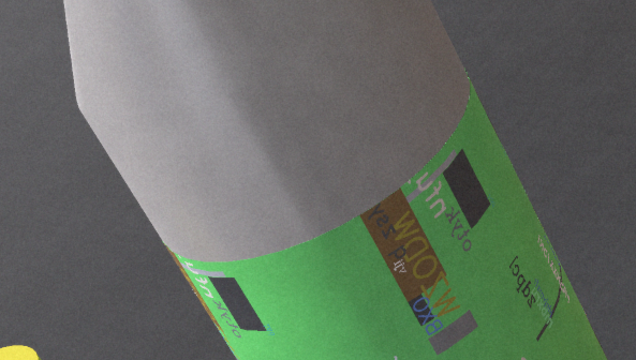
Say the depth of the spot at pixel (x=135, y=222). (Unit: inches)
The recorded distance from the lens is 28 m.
Roughly 28.3 inches. The 28 m figure must have the wrong number or unit.
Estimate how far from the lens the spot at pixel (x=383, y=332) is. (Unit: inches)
Maybe 12.6 inches.
